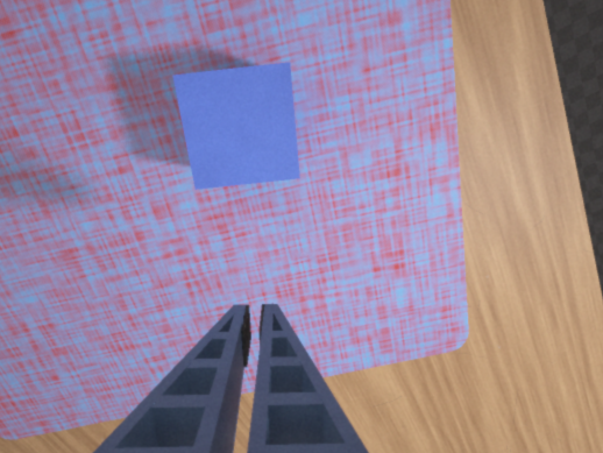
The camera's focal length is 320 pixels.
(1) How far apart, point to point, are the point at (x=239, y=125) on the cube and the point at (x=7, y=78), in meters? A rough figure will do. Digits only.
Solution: 0.15
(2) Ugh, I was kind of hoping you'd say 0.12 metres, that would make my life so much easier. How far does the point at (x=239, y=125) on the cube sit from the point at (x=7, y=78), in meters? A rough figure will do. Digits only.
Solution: 0.15
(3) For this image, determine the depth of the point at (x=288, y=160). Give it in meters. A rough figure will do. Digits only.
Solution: 0.15
